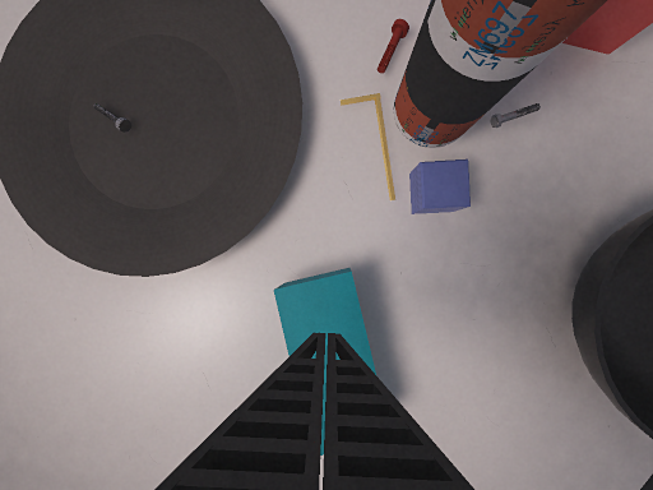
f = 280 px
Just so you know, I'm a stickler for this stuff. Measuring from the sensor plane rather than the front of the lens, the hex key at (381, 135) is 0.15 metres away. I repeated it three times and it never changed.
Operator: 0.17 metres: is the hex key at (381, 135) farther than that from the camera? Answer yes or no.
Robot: no
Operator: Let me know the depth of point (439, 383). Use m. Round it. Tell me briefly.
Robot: The camera is 0.15 metres from point (439, 383).
